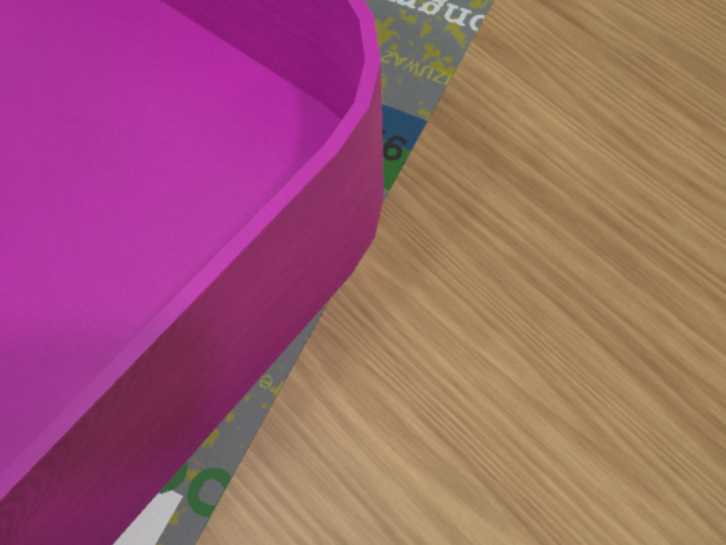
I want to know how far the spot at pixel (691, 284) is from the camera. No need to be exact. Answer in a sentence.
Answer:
That's 22 centimetres.
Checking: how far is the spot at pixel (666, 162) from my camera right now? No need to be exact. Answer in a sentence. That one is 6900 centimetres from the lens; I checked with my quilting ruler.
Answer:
That 6900 centimetres doesn't fit this picture. I'd estimate 24 centimetres.
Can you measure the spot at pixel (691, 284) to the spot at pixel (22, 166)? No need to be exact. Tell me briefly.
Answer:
Close to 21 centimetres.
